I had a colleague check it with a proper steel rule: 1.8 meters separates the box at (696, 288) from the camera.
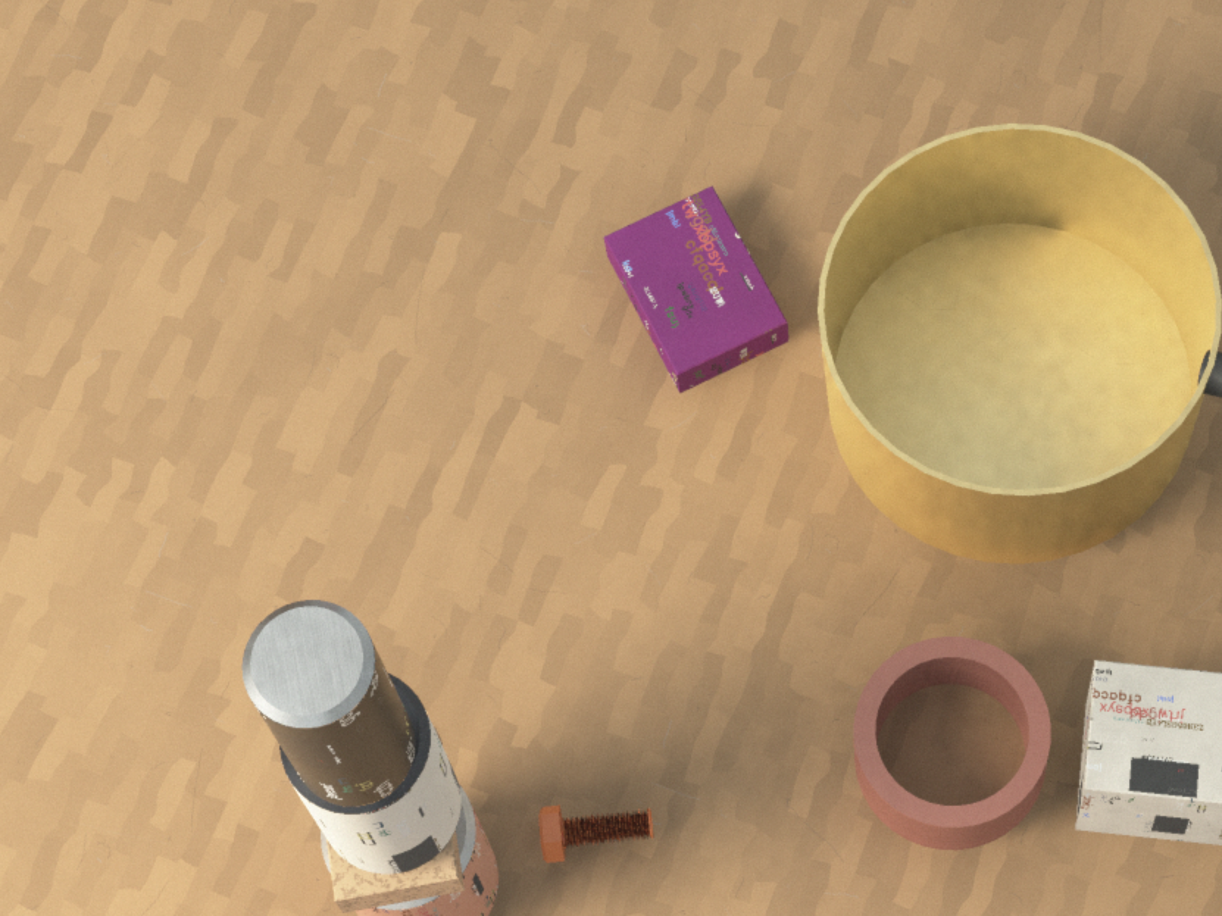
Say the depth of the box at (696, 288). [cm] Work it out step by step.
Depth ≈ 180.0 cm (given)
Answer: 180.0 cm
